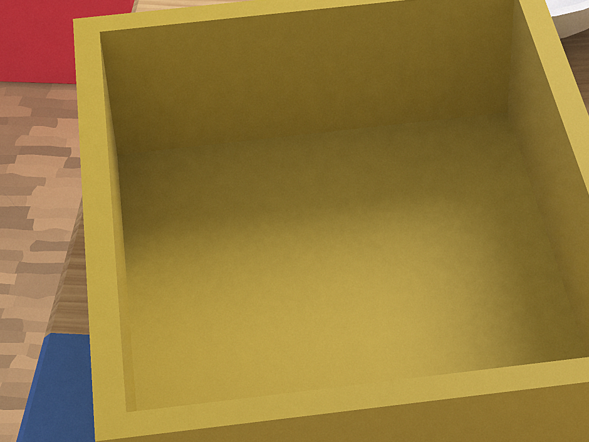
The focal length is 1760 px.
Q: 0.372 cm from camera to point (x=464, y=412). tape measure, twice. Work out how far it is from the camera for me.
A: It looks closer to 0.372 m, so I'd double-check that 0.372 cm.
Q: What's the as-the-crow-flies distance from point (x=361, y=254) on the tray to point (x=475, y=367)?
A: ~0.048 m
